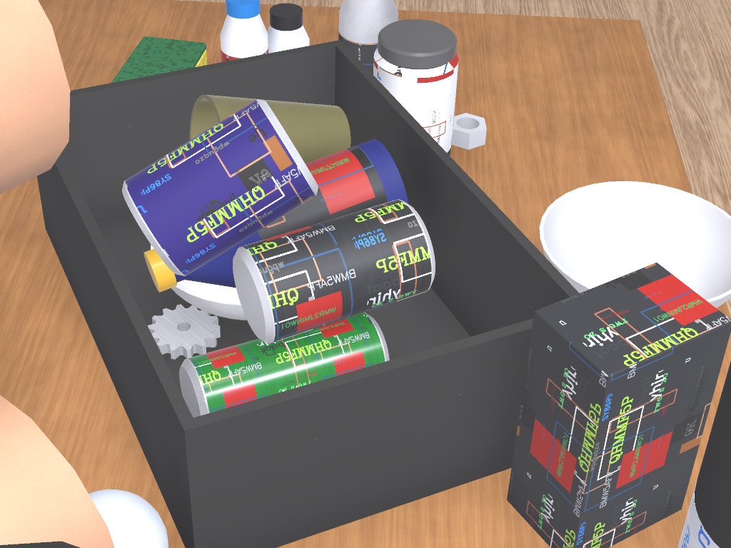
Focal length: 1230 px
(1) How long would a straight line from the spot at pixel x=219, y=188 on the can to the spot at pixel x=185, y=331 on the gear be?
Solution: about 151 millimetres
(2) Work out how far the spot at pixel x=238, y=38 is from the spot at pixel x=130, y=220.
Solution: about 196 millimetres
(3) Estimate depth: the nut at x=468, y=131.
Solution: about 1102 millimetres
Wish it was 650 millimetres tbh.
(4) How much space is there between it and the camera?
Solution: about 1102 millimetres
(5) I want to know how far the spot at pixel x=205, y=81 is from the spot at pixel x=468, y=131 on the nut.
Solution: about 256 millimetres
